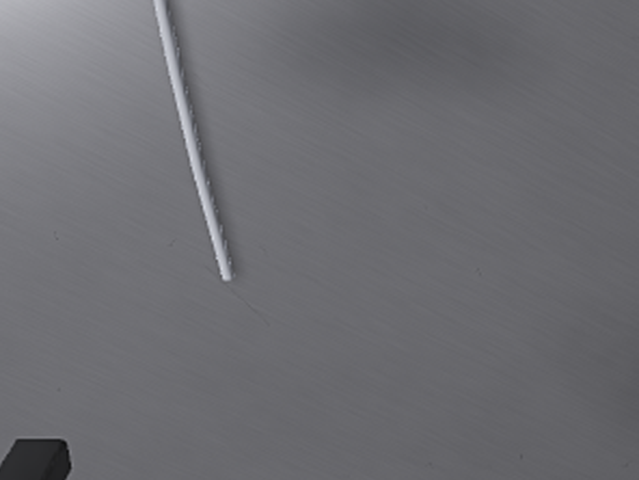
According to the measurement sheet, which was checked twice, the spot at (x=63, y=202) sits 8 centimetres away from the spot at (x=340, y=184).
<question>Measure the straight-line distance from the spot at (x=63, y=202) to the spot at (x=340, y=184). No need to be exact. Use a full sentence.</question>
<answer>The Euclidean distance from the spot at (x=63, y=202) to the spot at (x=340, y=184) measures 8 centimetres.</answer>
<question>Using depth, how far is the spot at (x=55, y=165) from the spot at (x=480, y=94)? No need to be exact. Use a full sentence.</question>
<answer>From the spot at (x=55, y=165) to the spot at (x=480, y=94) it is 12 centimetres.</answer>
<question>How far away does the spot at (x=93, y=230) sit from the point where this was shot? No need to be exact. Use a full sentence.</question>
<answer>The spot at (x=93, y=230) sits 25 centimetres from the camera.</answer>
